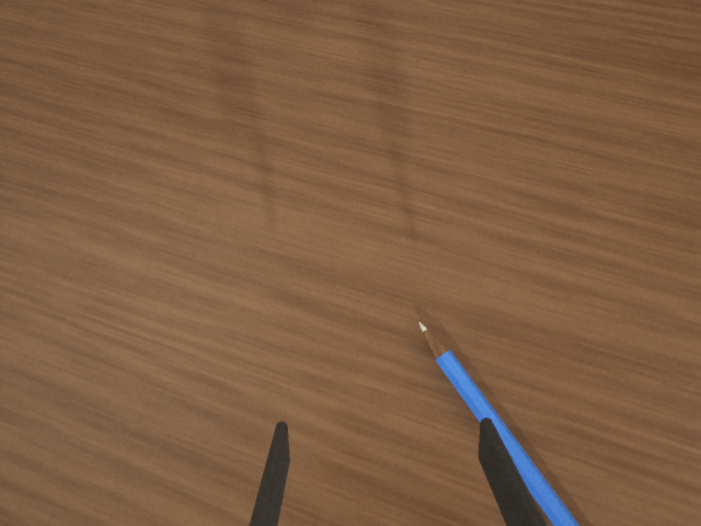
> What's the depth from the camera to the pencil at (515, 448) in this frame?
approx. 18.3 cm
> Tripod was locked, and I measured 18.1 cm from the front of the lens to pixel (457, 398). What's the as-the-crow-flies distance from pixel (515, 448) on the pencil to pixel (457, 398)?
approx. 2.8 cm
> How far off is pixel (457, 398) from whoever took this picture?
18.1 cm
